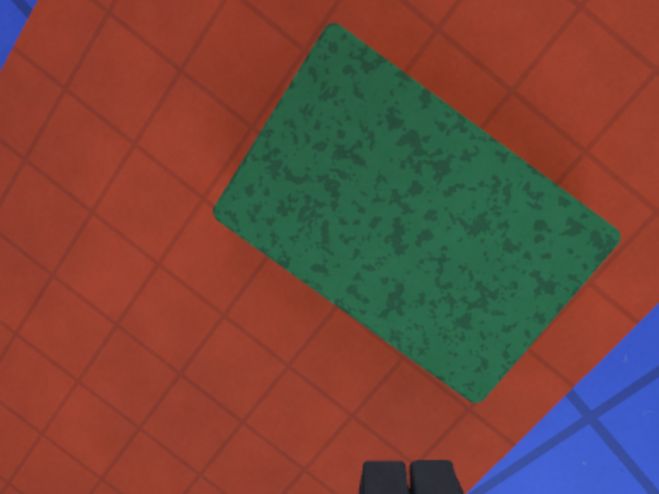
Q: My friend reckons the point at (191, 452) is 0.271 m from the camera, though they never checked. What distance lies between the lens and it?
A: roughly 0.21 m
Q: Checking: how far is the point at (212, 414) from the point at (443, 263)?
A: roughly 0.109 m
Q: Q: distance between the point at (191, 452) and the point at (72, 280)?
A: roughly 0.077 m
